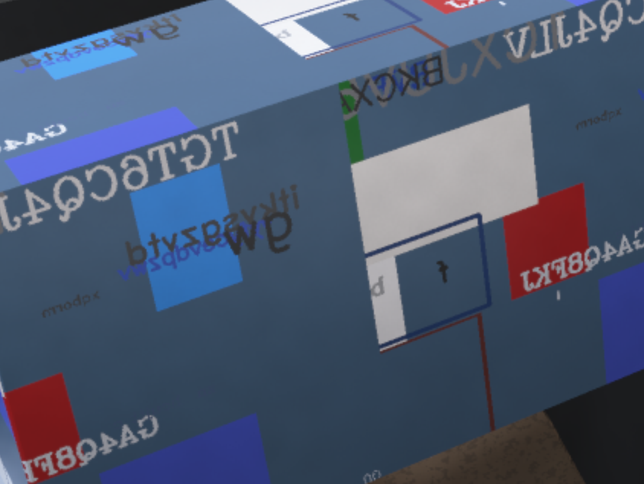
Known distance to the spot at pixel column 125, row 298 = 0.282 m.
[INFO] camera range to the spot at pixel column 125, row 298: 0.282 m.
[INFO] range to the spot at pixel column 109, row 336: 0.284 m.
